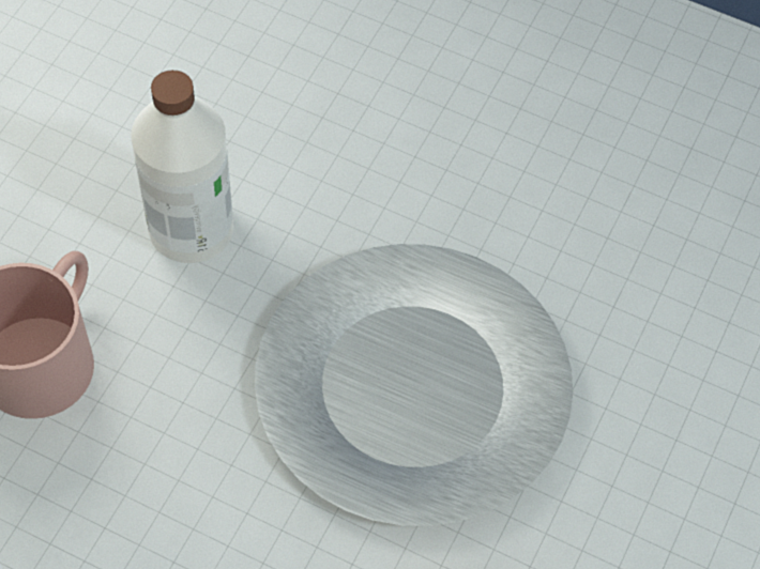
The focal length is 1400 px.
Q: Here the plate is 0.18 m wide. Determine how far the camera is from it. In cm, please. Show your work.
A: Physical size ≈ 18.0 cm (your figure)
Edge pixels: (255, 385), (572, 385)
Apparent size = 572 - 255 = 317 px
Depth = focal length · physical size / apparent size = 1400 · 18.0 / 317 = 79.5 cm
